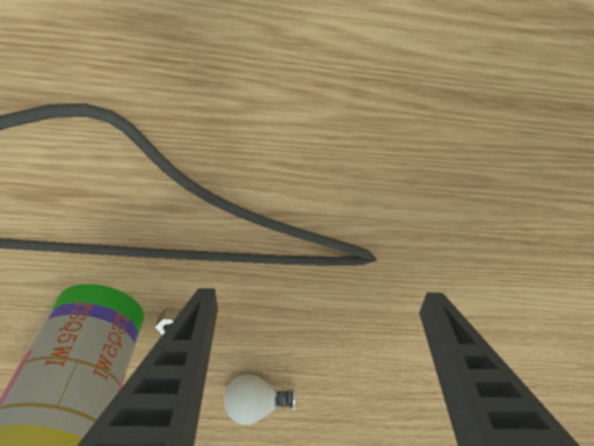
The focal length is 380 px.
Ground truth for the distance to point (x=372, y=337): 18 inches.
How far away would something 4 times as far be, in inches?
72 inches.
